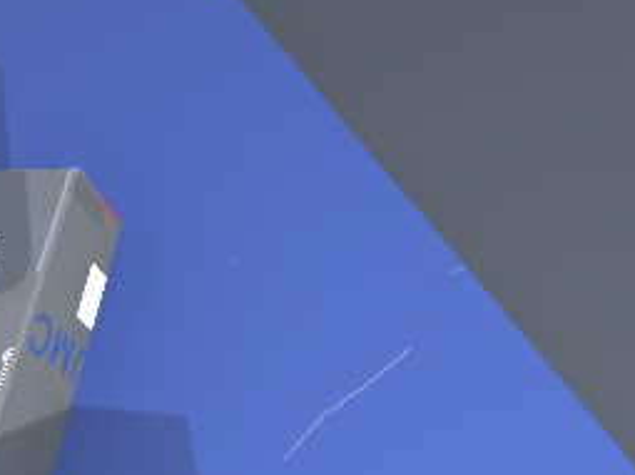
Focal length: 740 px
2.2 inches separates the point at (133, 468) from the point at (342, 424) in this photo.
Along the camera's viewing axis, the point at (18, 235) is 8 inches out.
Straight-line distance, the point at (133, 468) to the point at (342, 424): 2.2 inches.
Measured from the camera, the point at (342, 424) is 7.4 inches away.
